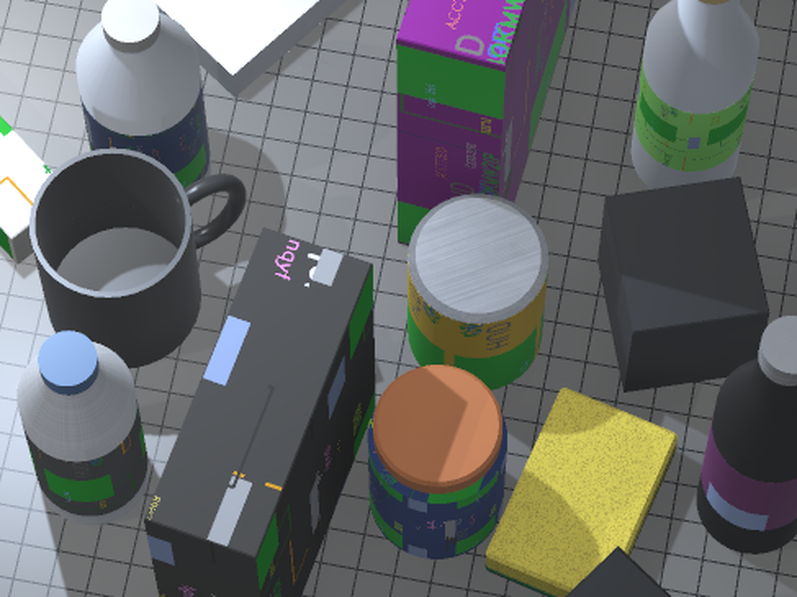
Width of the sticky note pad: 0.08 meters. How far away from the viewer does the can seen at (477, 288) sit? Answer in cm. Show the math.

Physical size ≈ 7.2 cm
Edges: (408, 291), (545, 291)
Size in the image = 545 - 408 = 137 px
Focal length ≈ 3730 px
Depth = focal length * physical size / size in the image = 3730 * 7.2 / 137 = 196.0 cm
